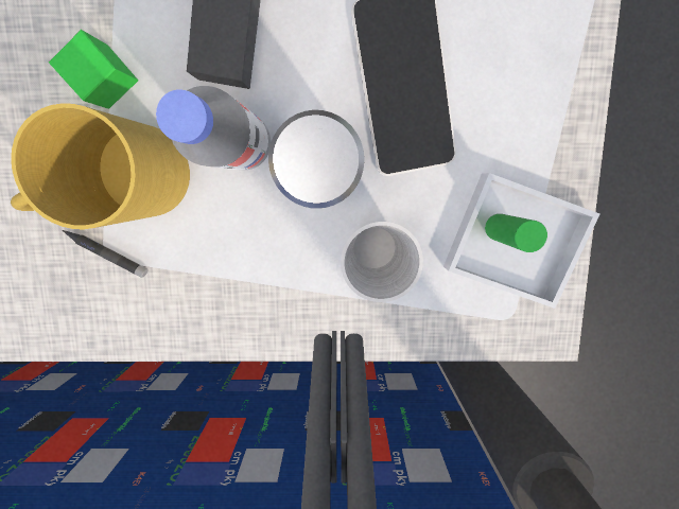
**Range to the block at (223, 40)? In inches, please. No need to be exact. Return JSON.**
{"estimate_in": 13}

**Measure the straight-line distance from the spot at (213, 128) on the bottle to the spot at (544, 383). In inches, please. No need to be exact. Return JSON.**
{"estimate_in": 47}

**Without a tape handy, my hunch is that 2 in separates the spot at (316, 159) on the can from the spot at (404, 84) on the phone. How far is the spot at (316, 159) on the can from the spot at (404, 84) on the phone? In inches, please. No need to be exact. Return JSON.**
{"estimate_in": 6}

